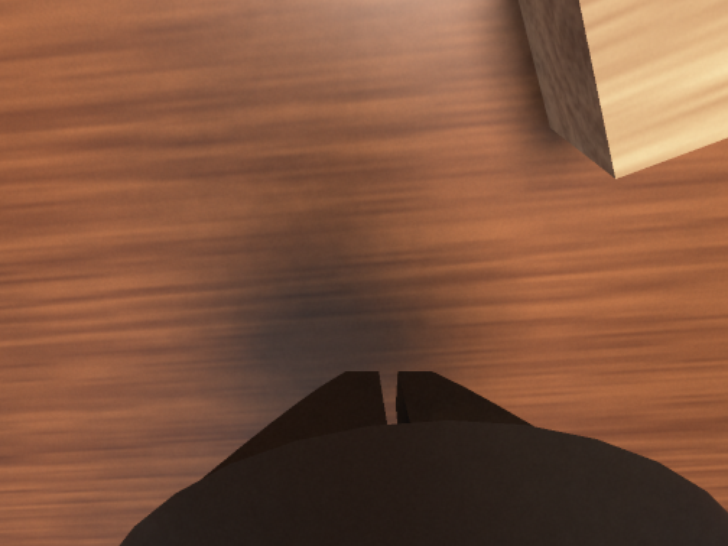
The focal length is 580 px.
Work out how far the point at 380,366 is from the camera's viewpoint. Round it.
Seen from the camera, the point at 380,366 lies at a depth of 0.2 metres.
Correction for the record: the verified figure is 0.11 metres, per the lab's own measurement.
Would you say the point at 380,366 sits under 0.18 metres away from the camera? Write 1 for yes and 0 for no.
1
